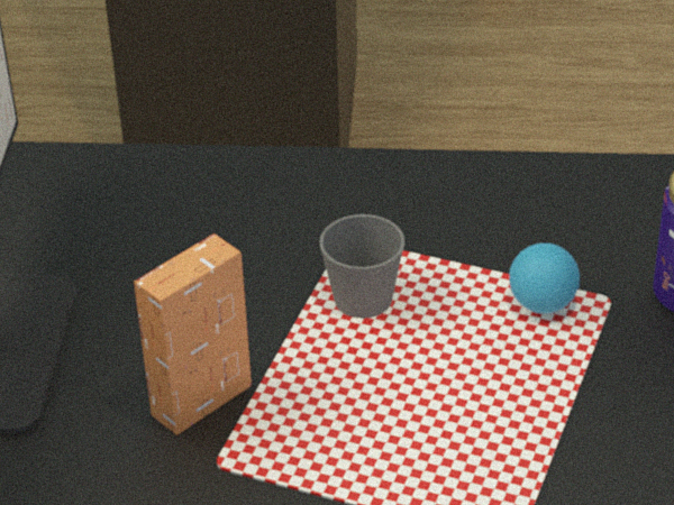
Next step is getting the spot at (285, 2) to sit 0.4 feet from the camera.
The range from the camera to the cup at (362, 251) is 5.9 feet.
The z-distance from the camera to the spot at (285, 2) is 9.6 feet.
